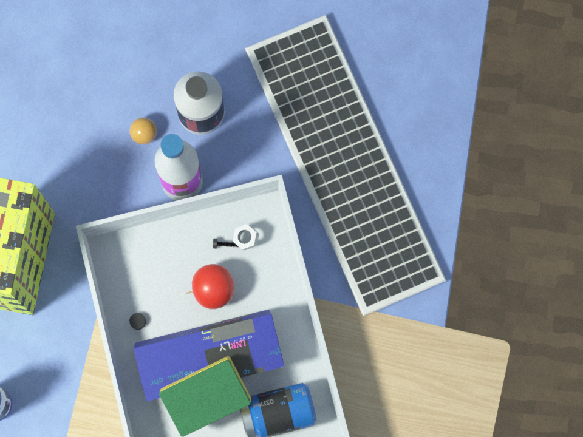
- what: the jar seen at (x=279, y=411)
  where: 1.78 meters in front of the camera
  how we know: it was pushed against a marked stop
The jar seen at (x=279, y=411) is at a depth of 1.78 meters.
